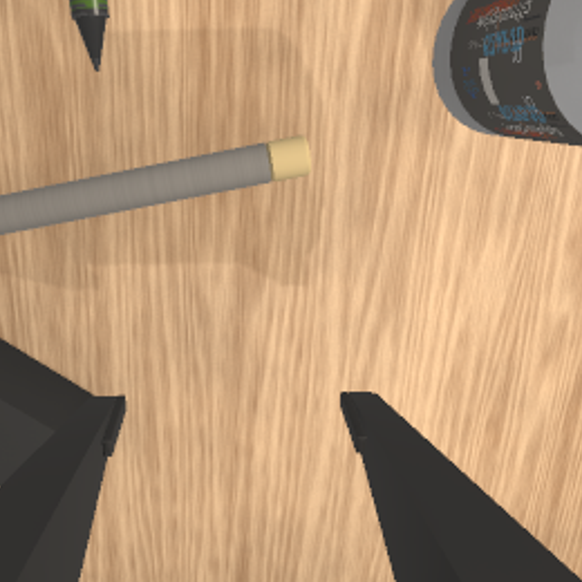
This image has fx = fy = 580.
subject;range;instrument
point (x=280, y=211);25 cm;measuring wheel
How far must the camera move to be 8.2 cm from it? 16.8 cm
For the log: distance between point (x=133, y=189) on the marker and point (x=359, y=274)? 10.5 cm
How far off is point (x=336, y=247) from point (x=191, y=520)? 16 cm
